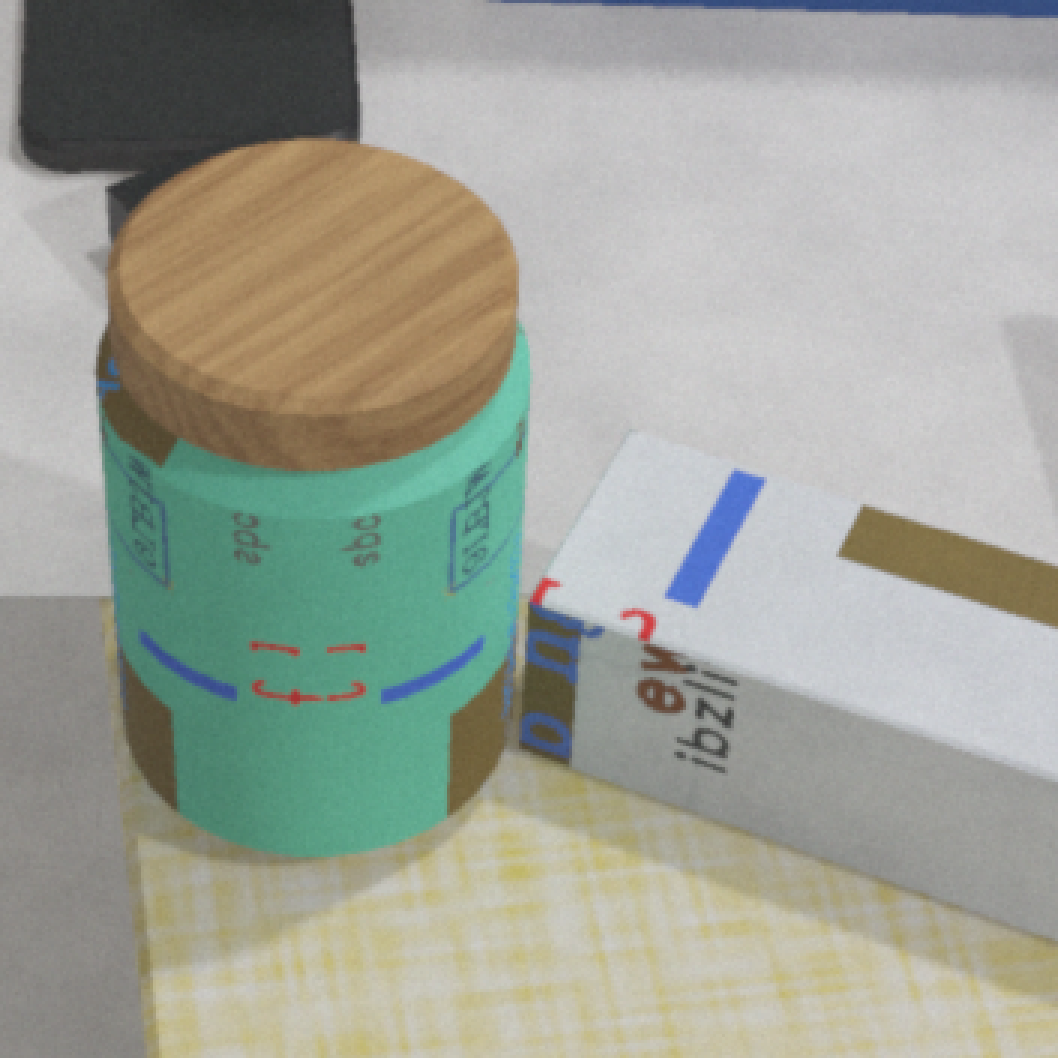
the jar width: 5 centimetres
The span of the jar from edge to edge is 5 centimetres.
